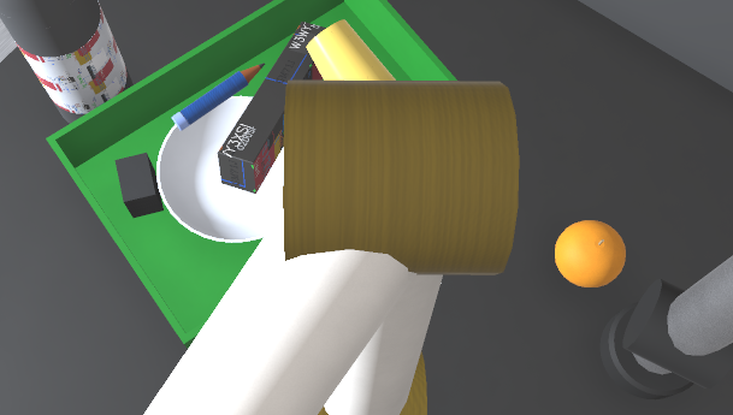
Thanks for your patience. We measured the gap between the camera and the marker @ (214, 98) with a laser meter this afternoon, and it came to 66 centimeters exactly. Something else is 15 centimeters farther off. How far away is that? That would be 81 centimeters.
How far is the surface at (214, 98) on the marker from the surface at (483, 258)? Straight line: 41.9 centimeters.
